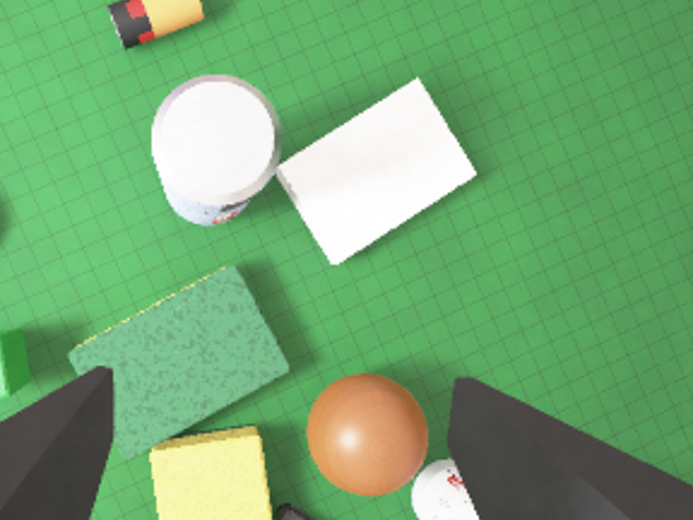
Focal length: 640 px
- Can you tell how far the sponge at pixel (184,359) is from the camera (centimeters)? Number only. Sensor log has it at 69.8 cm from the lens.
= 69.8
